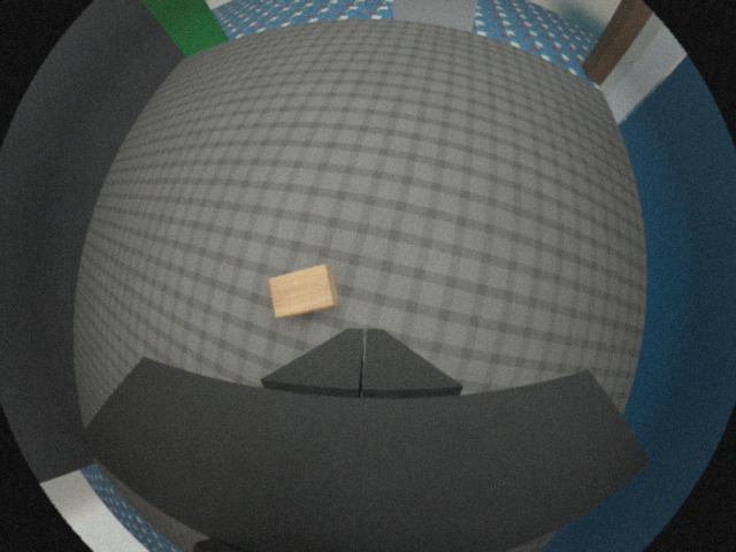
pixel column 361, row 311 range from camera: 193 mm
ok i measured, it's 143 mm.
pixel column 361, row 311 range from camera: 143 mm
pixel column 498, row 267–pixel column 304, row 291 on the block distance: 120 mm
